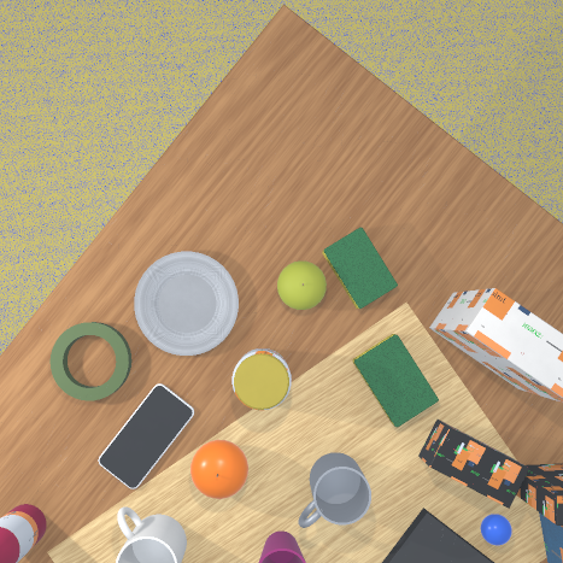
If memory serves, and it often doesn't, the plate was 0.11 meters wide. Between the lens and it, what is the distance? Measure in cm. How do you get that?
Physical span ≈ 14.9 cm
Edge pixels: (134, 303), (238, 303)
Apparent span = 238 - 134 = 104 px
Focal length ≈ 750 px
Distance = focal length × physical span / apparent span = 750 × 14.9 / 104 = 107.5 cm
